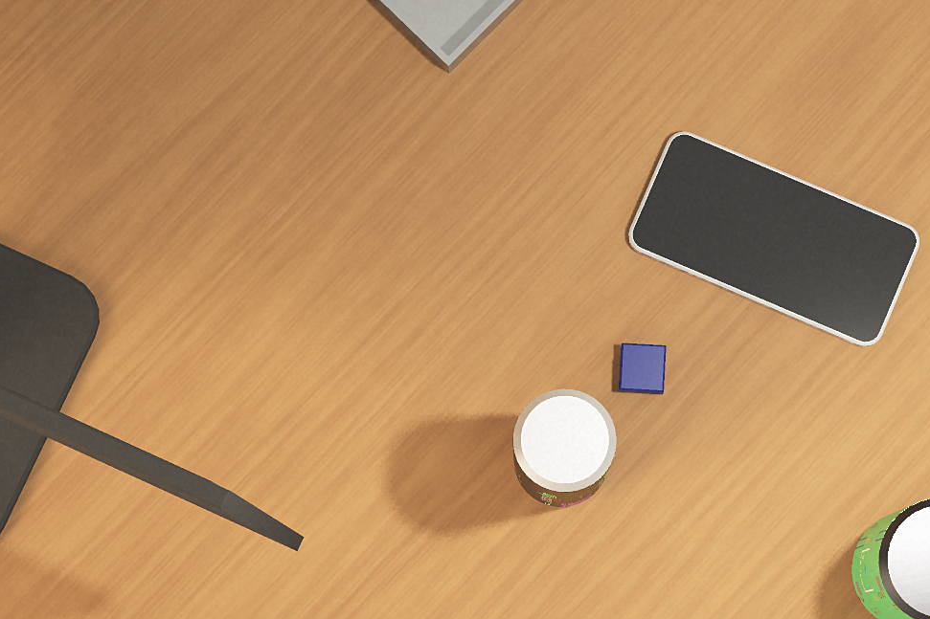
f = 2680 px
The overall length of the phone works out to 0.15 m.
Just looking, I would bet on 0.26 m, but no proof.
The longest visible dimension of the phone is 0.15 m.
